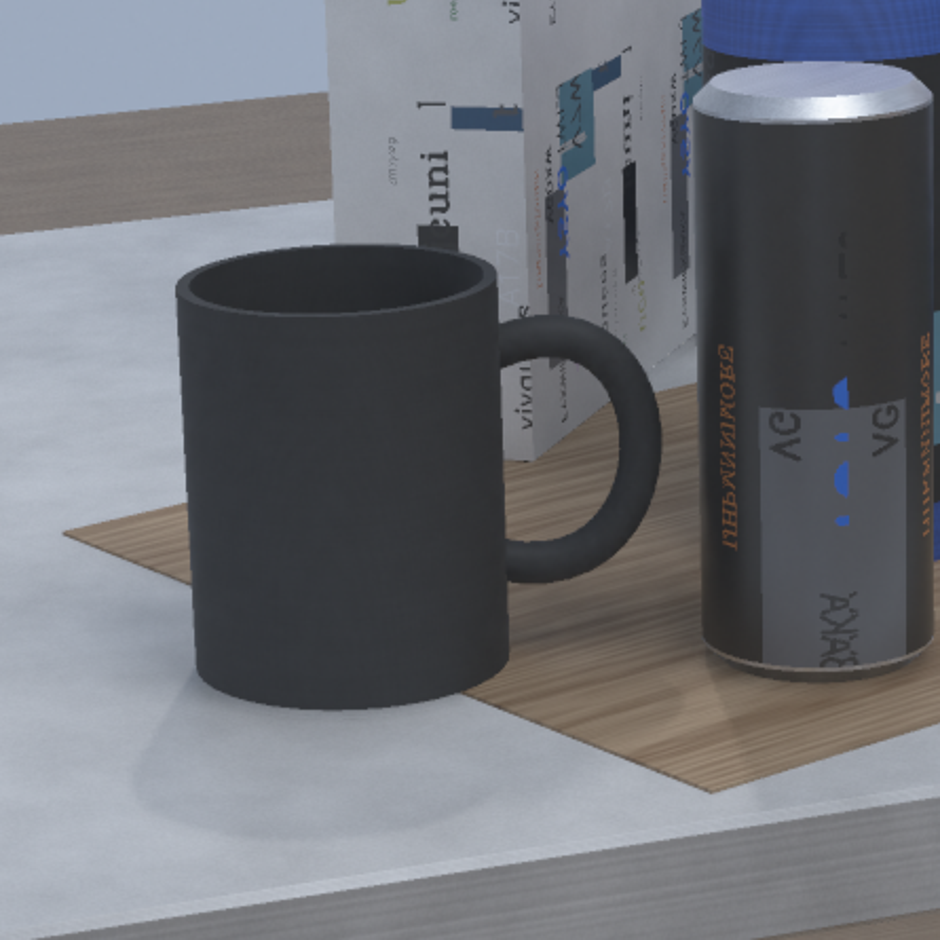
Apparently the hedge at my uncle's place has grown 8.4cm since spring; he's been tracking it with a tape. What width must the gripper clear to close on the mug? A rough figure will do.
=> 11cm
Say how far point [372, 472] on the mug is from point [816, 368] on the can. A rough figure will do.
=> 10cm
